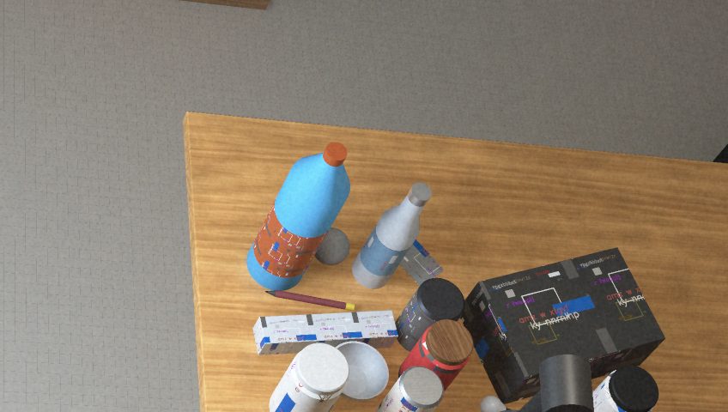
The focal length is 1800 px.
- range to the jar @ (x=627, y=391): 2.58 m
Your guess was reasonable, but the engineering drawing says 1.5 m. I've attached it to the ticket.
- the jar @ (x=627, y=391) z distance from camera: 1.5 m
